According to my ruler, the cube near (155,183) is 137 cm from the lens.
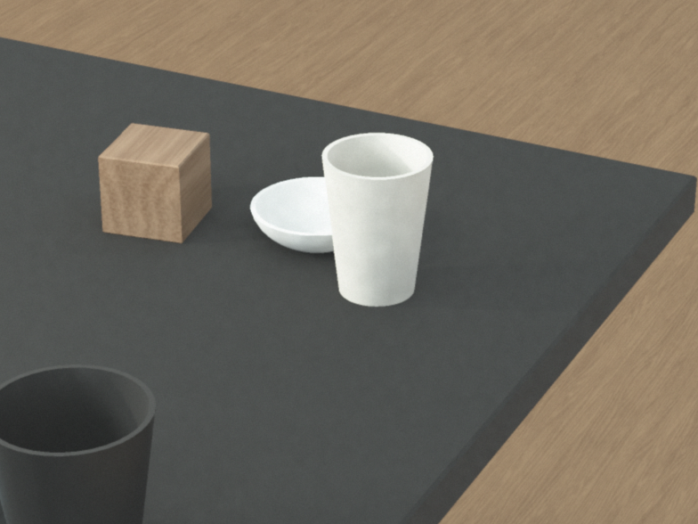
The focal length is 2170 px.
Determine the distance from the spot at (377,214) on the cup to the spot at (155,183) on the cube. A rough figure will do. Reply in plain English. I get 17 cm.
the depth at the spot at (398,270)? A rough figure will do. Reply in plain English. 130 cm.
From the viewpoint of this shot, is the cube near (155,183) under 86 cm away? no
